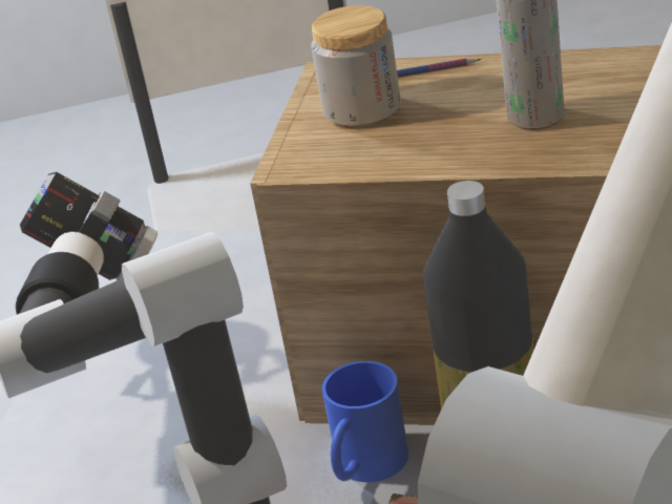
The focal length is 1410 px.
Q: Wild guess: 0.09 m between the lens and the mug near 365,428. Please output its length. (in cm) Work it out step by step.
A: Distance ≈ 134.7 cm
Edge pixels: (358, 361), (372, 481)
Size in the image = √((372 − 358)² + (481 − 361)²) = 121 px
Actual size = distance × size in the image ÷ focal length = 134.7 × 121 ÷ 1410 = 11.6 cm
